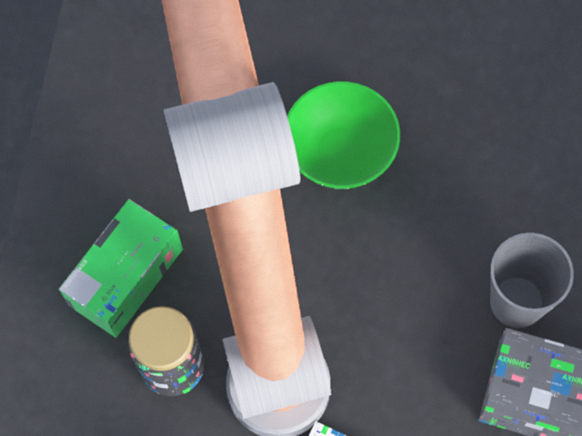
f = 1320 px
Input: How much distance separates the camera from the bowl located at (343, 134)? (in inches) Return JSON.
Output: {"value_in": 63.5}
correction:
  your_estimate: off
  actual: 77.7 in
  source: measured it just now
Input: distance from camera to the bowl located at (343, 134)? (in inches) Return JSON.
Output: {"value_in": 77.7}
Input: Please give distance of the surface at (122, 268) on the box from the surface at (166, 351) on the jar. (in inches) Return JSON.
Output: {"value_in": 6.7}
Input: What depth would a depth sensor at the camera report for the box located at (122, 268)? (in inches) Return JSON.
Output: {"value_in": 71.8}
